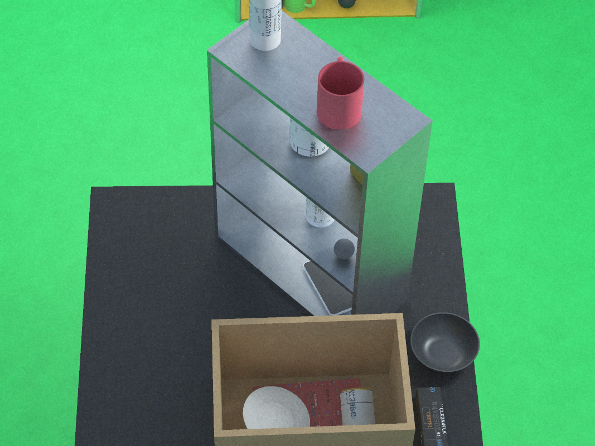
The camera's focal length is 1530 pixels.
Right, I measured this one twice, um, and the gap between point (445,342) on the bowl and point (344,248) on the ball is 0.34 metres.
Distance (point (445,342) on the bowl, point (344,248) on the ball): 0.34 metres
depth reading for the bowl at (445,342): 3.25 metres
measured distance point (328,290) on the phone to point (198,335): 0.3 metres
